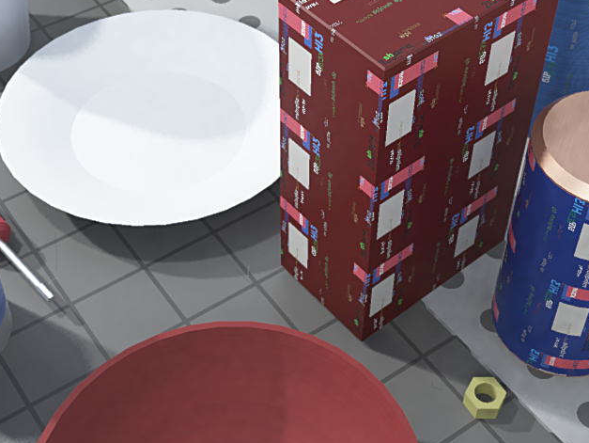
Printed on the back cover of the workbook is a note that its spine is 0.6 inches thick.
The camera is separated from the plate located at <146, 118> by 23.1 inches.
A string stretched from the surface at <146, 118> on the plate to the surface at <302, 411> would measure 8.2 inches.
